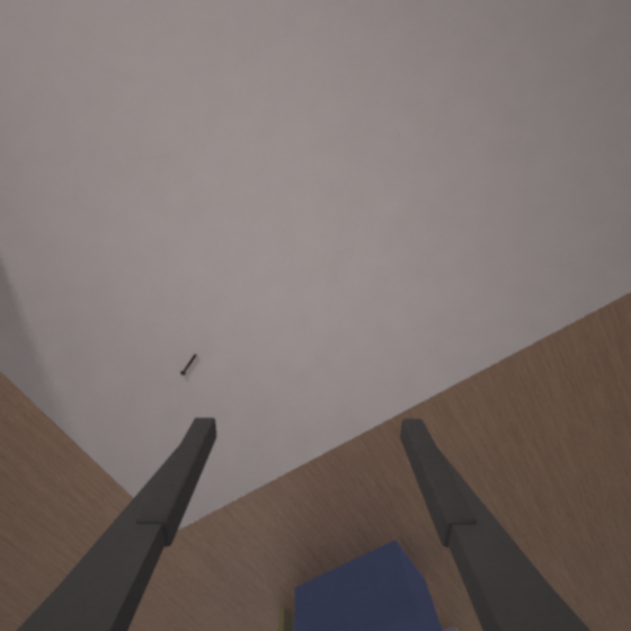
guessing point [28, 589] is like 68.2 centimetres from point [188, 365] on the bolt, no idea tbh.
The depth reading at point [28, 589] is 146.1 centimetres.
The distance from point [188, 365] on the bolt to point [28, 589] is 205.5 centimetres.
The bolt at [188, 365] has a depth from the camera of 30.5 centimetres.
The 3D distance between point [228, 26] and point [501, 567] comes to 32.3 centimetres.
